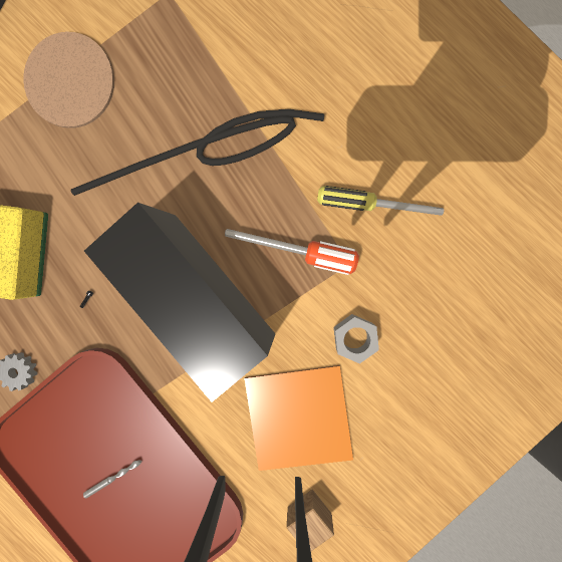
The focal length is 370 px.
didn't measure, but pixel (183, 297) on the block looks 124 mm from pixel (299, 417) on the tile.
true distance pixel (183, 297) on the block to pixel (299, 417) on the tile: 178 mm
